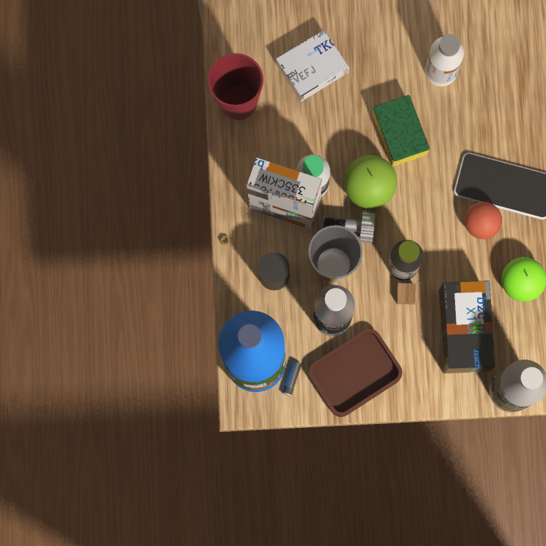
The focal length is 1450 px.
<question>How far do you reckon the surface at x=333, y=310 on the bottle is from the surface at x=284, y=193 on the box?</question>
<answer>0.18 metres</answer>
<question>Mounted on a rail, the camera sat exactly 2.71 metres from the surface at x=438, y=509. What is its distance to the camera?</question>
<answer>2.71 metres</answer>
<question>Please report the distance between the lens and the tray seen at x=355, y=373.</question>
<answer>2.14 metres</answer>
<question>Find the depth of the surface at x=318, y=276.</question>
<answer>2.17 metres</answer>
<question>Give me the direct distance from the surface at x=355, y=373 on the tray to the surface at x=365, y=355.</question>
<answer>0.03 metres</answer>
